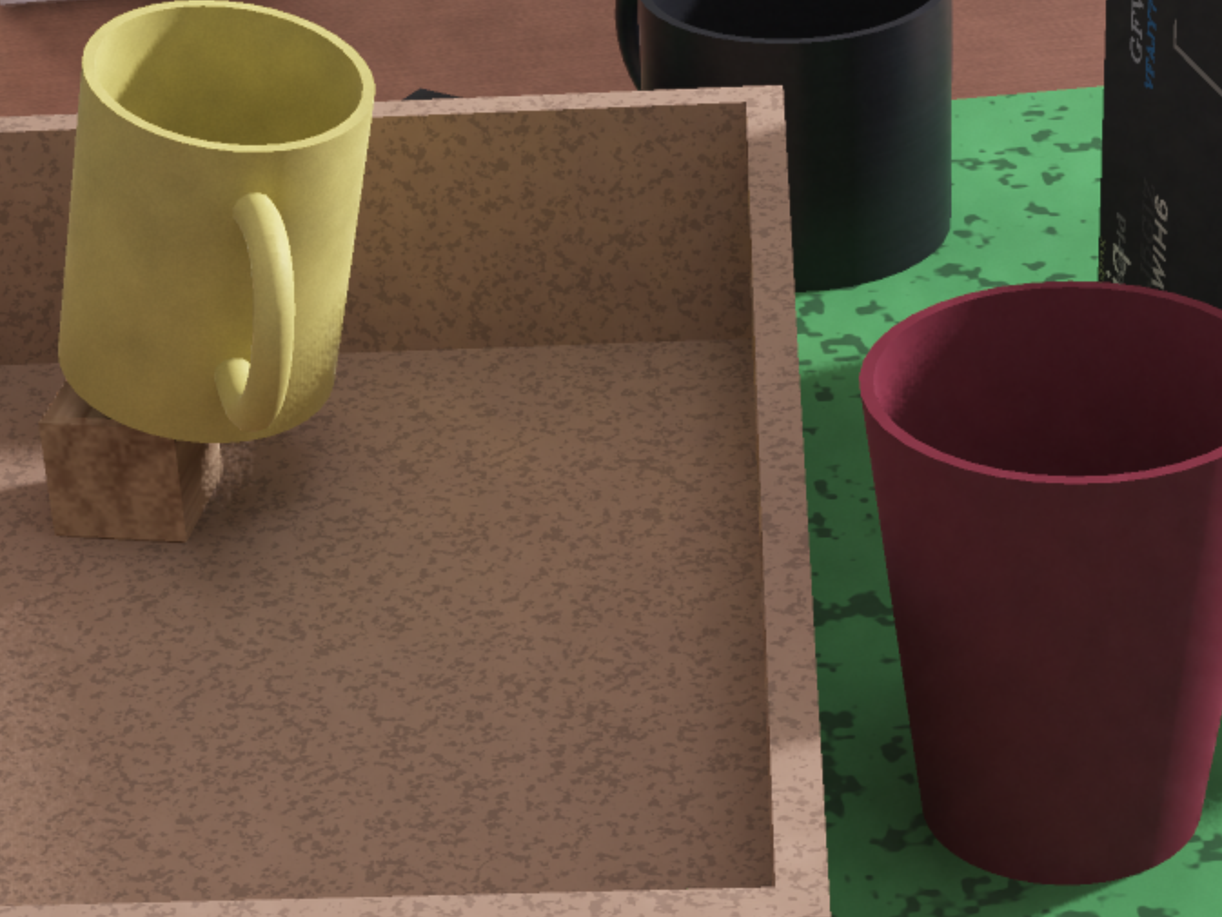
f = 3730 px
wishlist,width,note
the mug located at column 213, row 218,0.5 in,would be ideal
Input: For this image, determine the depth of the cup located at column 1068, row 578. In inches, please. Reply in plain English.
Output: The camera is 30.5 in from the cup located at column 1068, row 578.
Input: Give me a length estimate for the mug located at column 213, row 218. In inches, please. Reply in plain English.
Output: Approximately 4.4 in.
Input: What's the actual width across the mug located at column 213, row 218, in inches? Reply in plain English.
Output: 2.8 in
